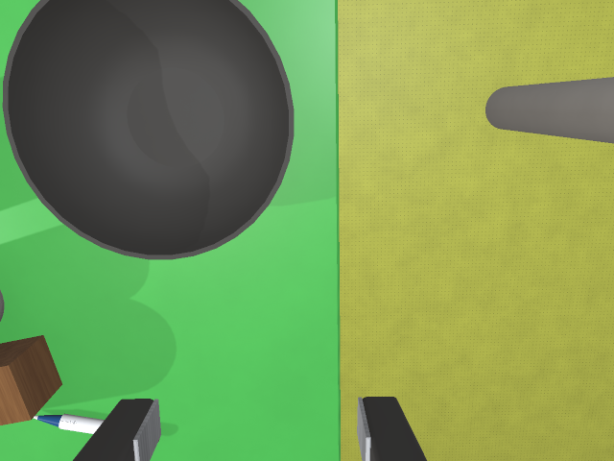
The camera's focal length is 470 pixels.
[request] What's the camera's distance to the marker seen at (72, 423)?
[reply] Depth: 37.1 centimeters.
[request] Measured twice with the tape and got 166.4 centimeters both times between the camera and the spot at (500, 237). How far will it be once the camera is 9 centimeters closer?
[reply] Going by the figure you gave, it's 157.4 centimeters.
